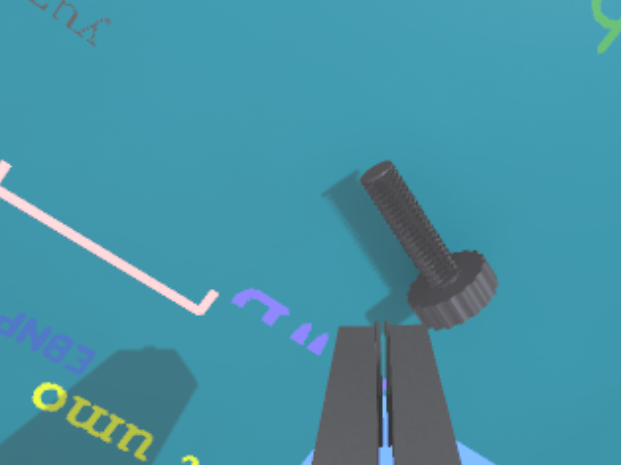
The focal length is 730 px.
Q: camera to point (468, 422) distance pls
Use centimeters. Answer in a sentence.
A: Seen from the camera, point (468, 422) lies at a depth of 22.2 centimeters.
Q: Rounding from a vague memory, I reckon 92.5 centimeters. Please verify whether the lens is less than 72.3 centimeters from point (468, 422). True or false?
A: true
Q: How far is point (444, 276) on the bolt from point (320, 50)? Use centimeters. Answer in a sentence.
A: The 3D distance between point (444, 276) on the bolt and point (320, 50) comes to 6.6 centimeters.
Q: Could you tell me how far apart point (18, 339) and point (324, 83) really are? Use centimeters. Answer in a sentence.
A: A straight line from point (18, 339) to point (324, 83) would be 10.5 centimeters long.
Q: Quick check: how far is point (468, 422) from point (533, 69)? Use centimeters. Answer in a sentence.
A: The direct distance between point (468, 422) and point (533, 69) works out to 10.8 centimeters.
